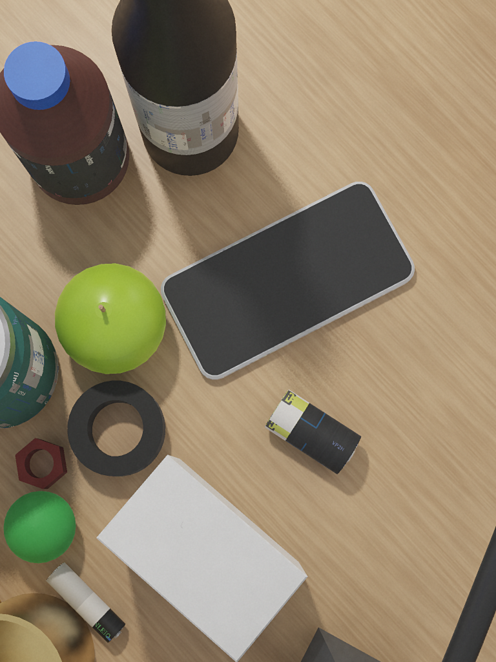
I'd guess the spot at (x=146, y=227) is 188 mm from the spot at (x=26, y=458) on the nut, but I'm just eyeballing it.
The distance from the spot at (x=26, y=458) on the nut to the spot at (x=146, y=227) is 155 mm.
